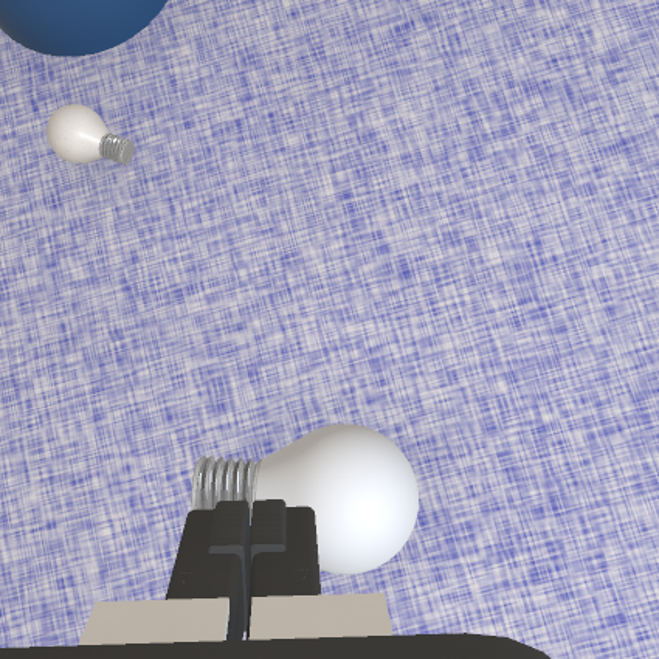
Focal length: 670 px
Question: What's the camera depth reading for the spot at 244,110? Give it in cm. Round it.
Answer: 33 centimetres

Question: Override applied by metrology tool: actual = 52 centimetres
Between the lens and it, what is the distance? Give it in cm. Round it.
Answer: 52 centimetres

